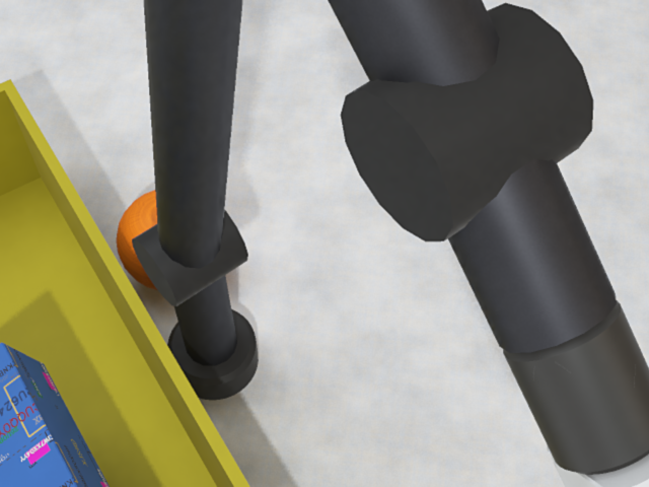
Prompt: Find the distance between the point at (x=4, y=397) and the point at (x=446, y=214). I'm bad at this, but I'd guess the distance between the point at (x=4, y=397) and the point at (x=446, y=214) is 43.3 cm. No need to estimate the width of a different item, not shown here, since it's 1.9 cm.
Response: 43.2 cm

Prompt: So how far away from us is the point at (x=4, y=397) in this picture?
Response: 63.8 cm

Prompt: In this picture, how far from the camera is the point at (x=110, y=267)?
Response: 71.8 cm

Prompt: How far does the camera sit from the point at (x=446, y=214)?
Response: 29 cm

